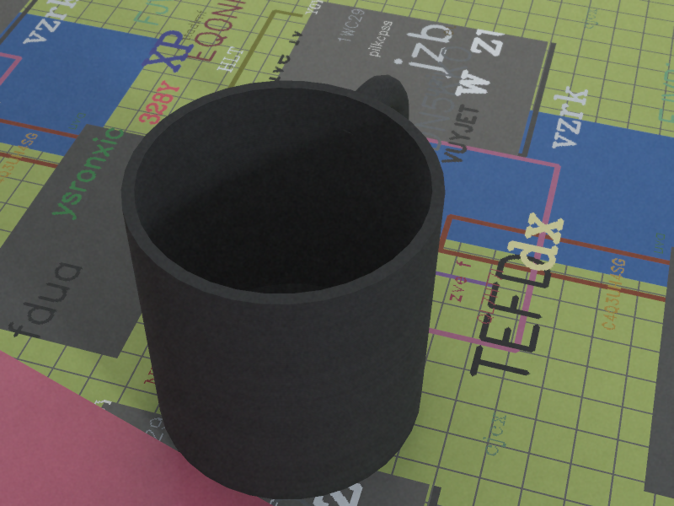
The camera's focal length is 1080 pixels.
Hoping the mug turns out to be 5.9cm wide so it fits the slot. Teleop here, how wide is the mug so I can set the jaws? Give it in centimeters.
7.2
